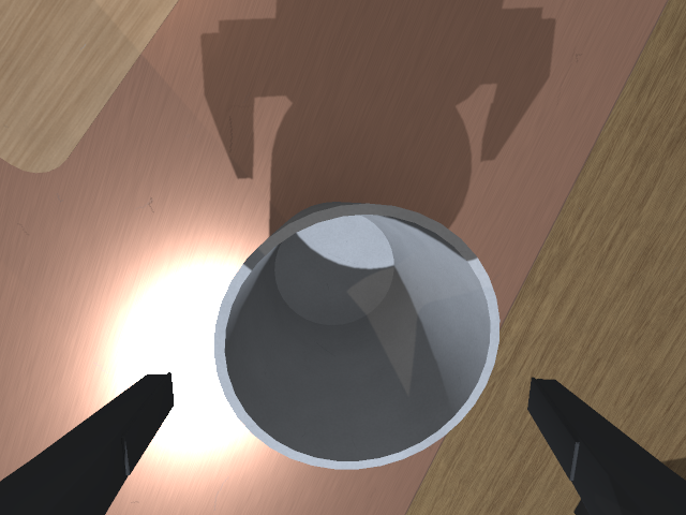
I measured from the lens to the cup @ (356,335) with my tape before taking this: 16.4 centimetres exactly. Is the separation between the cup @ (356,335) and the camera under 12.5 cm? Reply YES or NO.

NO

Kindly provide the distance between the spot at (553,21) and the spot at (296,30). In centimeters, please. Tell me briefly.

I get 8.2 cm.

